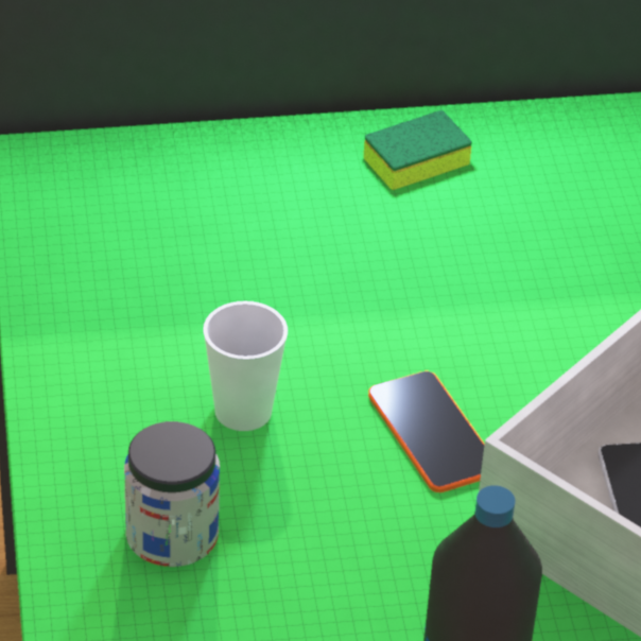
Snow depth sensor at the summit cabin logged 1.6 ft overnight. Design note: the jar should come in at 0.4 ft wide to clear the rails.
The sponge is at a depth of 8.8 ft.
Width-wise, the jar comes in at 0.3 ft.
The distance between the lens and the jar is 7.4 ft.
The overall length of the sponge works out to 0.4 ft.
